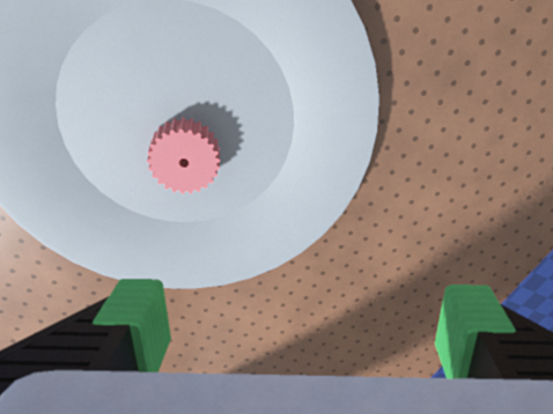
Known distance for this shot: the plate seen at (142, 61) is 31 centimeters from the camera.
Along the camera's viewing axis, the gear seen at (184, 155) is 32.2 centimeters out.
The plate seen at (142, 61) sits 31 centimeters from the camera.
